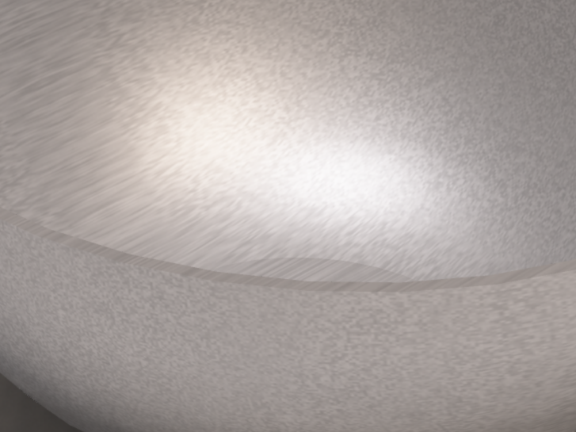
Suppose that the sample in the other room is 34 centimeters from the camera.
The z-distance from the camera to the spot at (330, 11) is 73.2 centimeters.
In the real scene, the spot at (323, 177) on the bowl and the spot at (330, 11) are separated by 3.6 centimeters, point to point.
